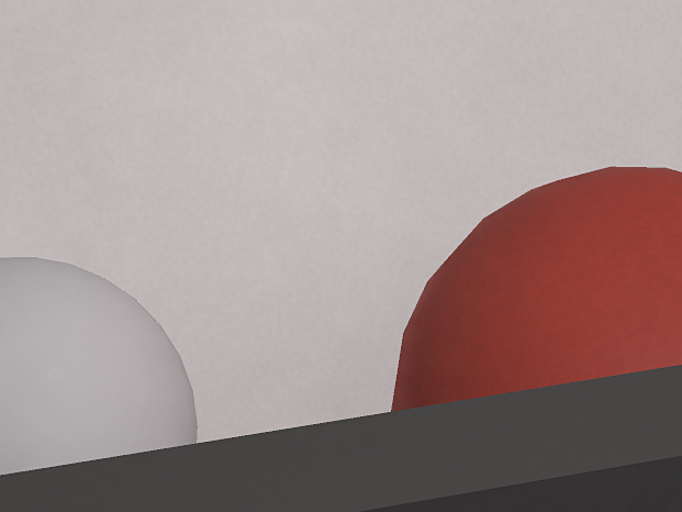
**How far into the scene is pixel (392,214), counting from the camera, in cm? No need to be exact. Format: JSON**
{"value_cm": 45}

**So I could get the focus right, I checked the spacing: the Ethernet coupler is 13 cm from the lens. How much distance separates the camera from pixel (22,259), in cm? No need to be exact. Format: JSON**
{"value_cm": 40}

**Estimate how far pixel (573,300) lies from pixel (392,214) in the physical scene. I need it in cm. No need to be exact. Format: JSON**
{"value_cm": 6}

